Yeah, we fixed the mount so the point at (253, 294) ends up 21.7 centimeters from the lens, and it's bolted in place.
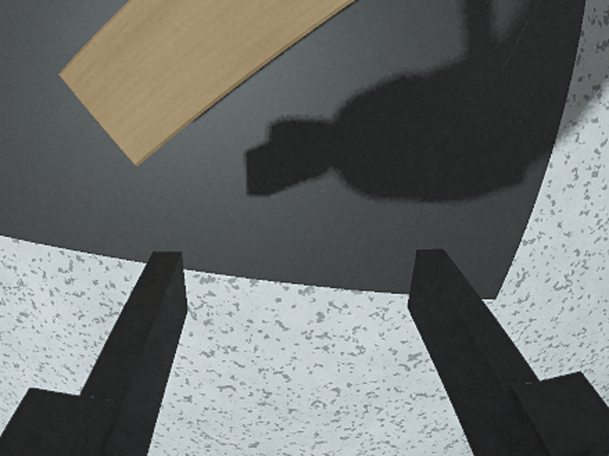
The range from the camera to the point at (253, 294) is 21.7 centimeters.
